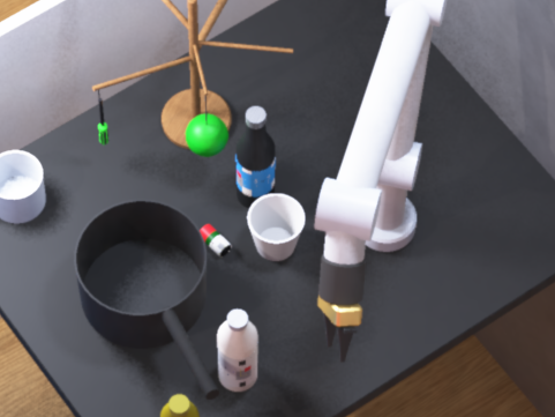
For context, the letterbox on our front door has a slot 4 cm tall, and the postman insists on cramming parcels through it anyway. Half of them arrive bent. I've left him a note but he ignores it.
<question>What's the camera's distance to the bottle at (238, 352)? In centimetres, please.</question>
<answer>It's 362 cm away.</answer>
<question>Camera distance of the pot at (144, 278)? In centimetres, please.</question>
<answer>Roughly 383 cm from the viewpoint.</answer>
